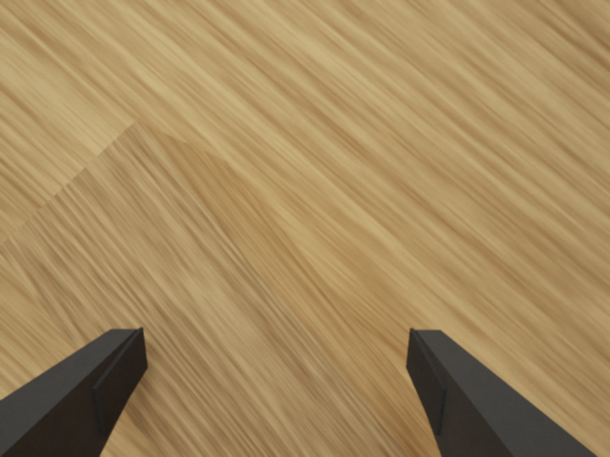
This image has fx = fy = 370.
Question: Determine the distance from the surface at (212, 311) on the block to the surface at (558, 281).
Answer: 15.6 cm.

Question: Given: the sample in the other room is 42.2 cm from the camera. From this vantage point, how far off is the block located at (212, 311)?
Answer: 10.2 cm.

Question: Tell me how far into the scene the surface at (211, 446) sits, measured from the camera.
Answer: 10.4 cm.

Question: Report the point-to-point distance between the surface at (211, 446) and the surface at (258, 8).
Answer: 18.2 cm.

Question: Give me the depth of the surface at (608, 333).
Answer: 16.7 cm.

